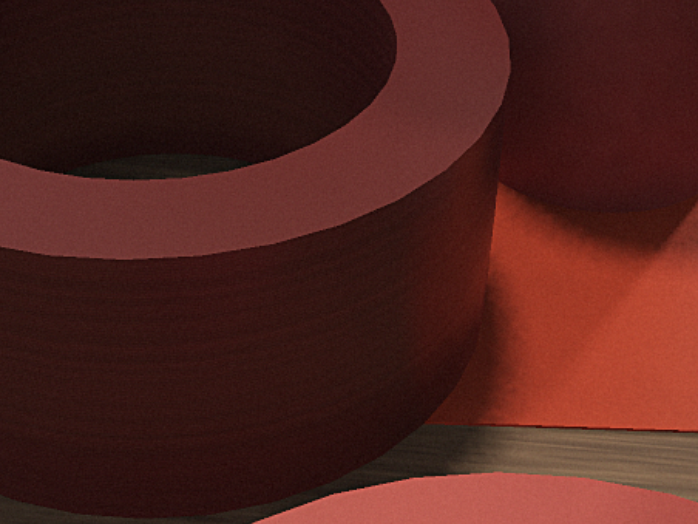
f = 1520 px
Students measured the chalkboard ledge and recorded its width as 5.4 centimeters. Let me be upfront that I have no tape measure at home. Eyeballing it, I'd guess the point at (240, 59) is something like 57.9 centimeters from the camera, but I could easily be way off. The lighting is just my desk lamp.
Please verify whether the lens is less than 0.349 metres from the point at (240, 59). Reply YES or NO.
YES
